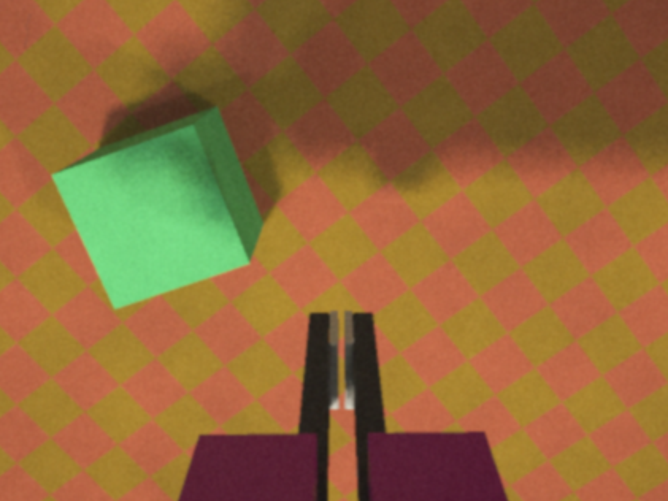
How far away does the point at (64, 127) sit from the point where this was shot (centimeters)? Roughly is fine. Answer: About 21 centimetres.
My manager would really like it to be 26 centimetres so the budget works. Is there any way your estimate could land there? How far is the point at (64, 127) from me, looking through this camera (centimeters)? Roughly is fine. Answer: About 21 centimetres.
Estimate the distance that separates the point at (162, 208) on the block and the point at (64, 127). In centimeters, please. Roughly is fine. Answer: About 5 centimetres.
